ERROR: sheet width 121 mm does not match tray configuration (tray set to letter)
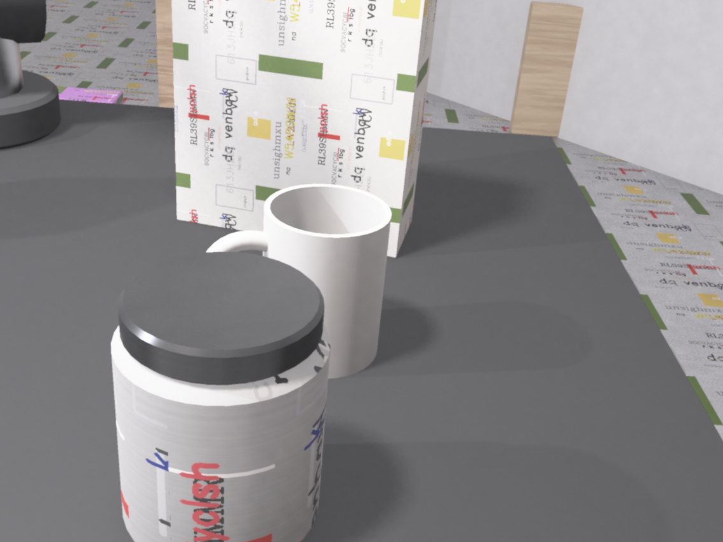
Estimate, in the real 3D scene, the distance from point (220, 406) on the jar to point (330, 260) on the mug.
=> 150 mm
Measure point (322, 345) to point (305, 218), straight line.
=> 170 mm
